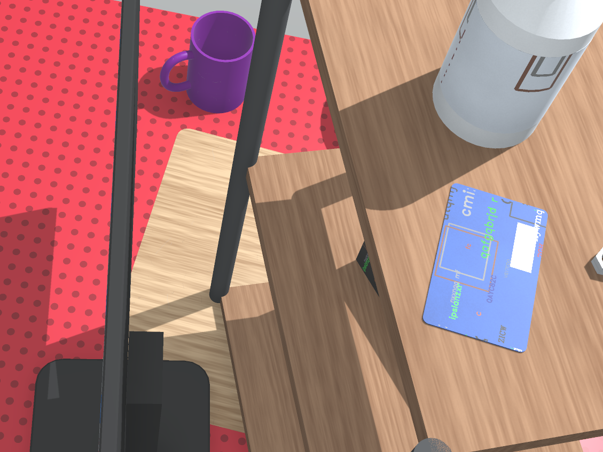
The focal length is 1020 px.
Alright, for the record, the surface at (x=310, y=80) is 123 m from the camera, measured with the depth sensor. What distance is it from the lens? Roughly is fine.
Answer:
It looks closer to 123 centimetres, so I'd double-check that 123 m.
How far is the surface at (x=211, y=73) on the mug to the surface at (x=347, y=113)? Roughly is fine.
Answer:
58 centimetres
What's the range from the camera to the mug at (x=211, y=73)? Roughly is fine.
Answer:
112 centimetres
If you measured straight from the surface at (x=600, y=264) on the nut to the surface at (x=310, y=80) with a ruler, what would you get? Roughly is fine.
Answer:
74 centimetres
